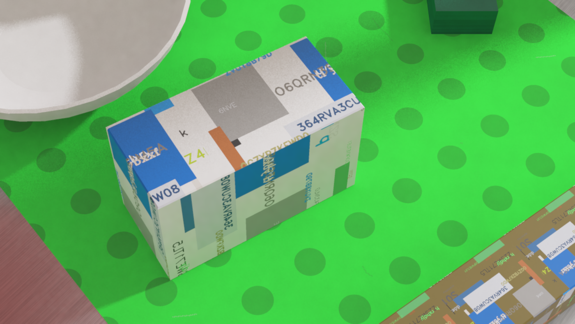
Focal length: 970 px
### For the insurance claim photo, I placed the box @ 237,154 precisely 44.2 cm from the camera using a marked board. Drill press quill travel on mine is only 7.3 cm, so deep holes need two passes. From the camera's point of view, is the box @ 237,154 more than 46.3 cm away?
no

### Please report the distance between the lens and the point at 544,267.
45.2 cm

